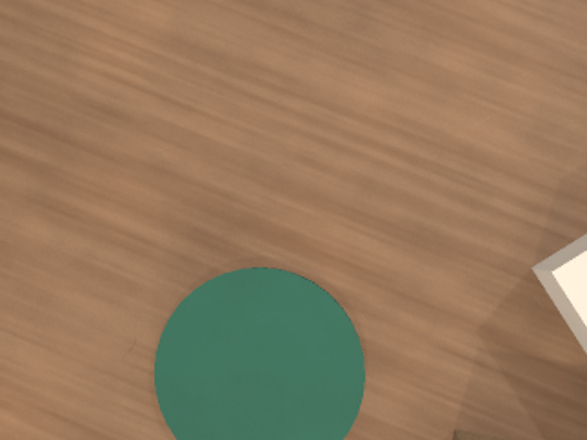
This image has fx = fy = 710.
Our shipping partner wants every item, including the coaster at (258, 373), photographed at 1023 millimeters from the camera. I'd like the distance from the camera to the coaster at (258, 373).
307 millimeters
